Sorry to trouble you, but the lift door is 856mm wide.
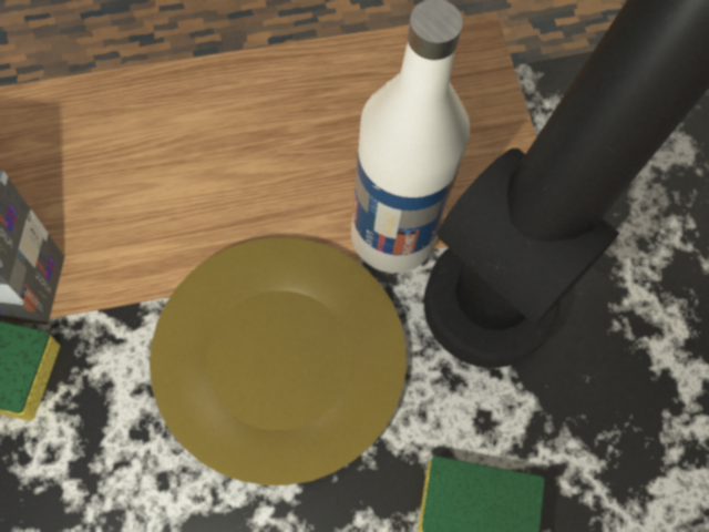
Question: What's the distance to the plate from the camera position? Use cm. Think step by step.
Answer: Physical size ≈ 20.9 cm
Endpoints: (150, 361), (406, 361)
Size in pixels = 406 − 150 = 256 px
Focal length ≈ 870 px
Depth = focal length × physical size / size in pixels = 870 × 20.9 / 256 = 71.0 cm
